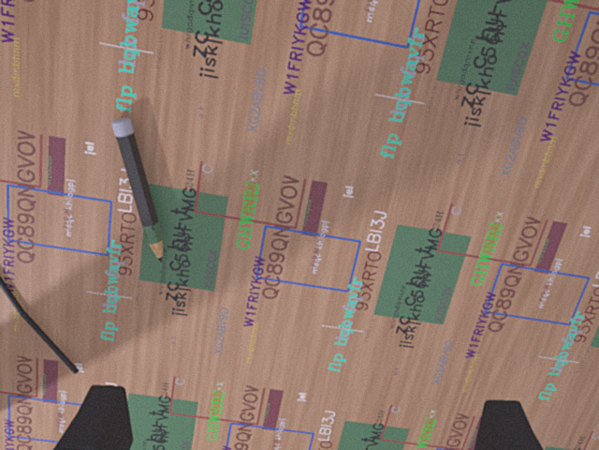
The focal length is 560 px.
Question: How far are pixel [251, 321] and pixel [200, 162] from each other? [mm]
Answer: 115 mm

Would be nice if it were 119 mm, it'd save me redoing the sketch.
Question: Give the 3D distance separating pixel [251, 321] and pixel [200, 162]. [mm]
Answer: 115 mm

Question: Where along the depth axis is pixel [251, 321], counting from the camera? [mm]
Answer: 383 mm

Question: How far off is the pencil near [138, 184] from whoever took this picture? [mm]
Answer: 334 mm

